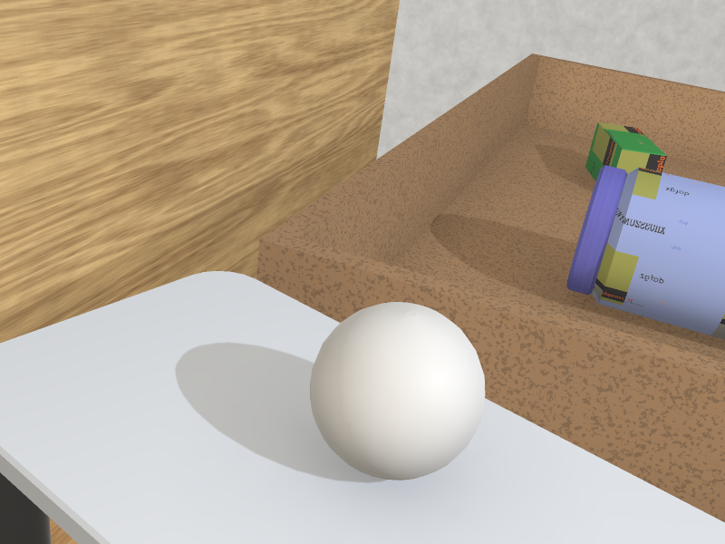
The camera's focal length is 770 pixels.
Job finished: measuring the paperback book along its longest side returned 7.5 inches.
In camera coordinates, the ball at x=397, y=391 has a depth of 6.6 inches.
